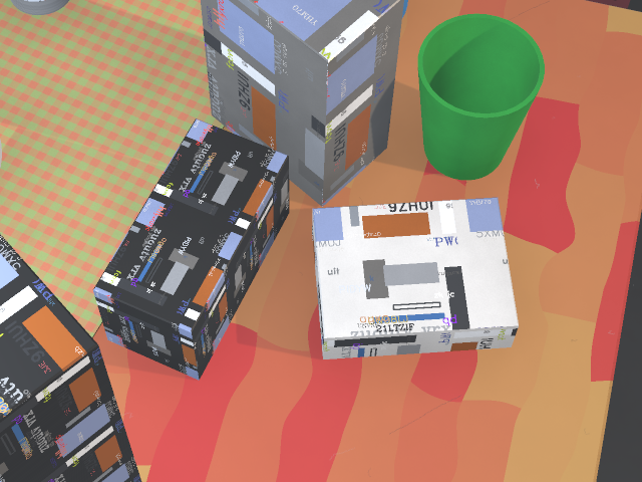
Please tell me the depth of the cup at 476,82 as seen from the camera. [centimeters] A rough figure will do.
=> I'd estimate 86 centimetres.
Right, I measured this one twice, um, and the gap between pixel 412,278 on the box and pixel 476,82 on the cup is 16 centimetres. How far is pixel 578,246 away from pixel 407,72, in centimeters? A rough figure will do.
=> Straight line: 18 centimetres.
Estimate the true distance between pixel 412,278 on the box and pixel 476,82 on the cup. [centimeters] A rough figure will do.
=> It comes to 16 centimetres.
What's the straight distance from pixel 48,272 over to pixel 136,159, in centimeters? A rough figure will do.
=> Straight line: 10 centimetres.
